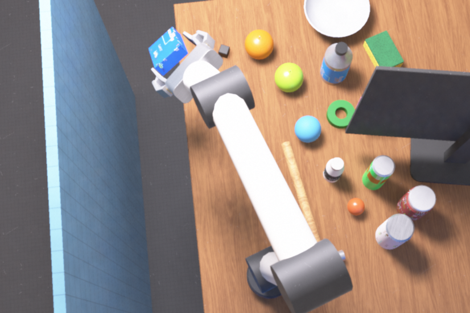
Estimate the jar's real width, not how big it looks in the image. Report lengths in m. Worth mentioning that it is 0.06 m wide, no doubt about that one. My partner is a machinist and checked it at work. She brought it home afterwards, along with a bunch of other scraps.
0.06 m
